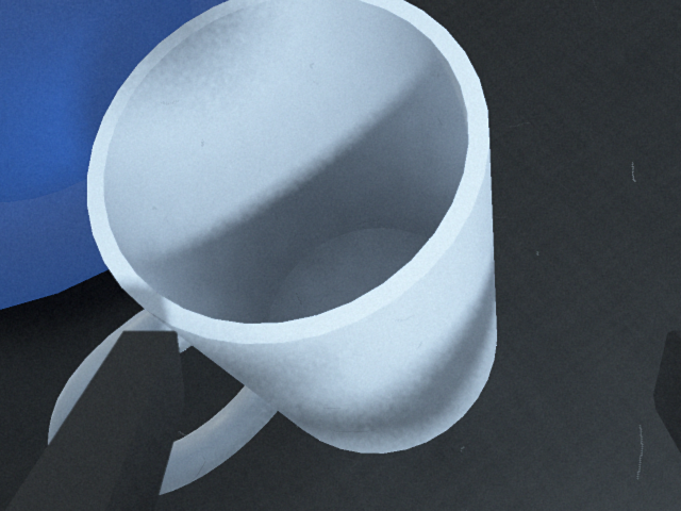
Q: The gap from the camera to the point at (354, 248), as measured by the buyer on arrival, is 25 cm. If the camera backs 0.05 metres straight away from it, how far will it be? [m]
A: 0.3
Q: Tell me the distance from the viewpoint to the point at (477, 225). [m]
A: 0.134
